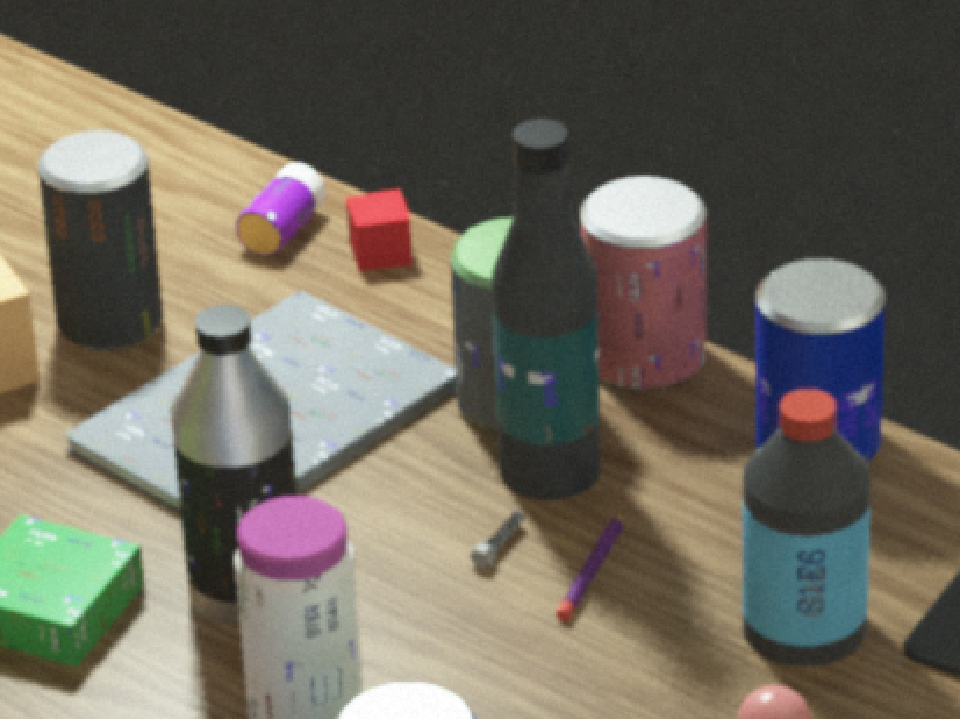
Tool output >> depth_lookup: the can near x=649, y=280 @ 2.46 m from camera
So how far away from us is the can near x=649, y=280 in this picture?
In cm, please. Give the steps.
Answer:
Distance ≈ 246.0 cm (given)
Answer: 246.0 cm
